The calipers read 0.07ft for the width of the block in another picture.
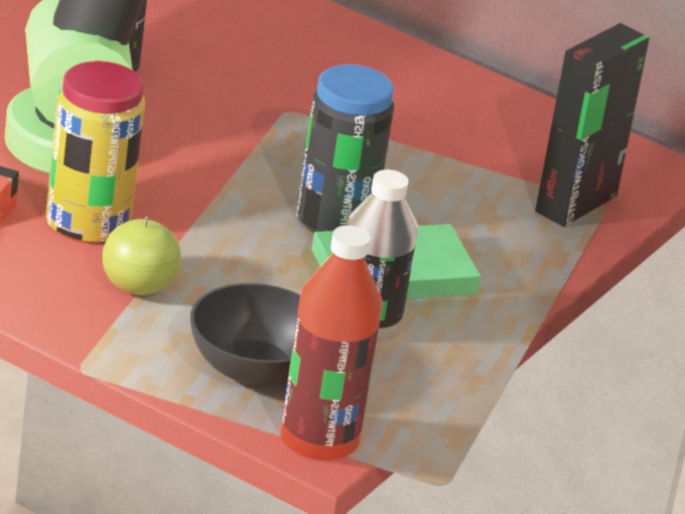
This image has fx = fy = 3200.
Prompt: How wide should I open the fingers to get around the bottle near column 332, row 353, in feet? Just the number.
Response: 0.2

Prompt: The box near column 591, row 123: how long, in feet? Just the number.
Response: 0.6

